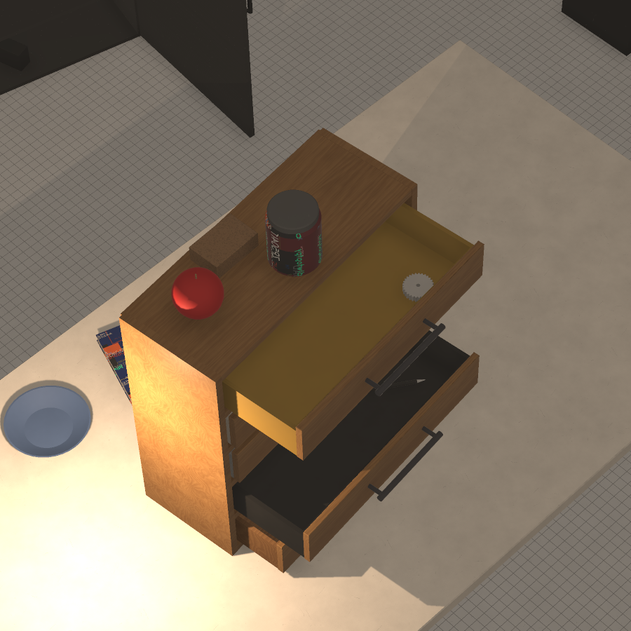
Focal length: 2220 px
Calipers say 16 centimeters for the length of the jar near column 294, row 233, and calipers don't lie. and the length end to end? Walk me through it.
True span ~ 16.0 cm, as given
No estimate is needed, so the answer is 16.0 cm.
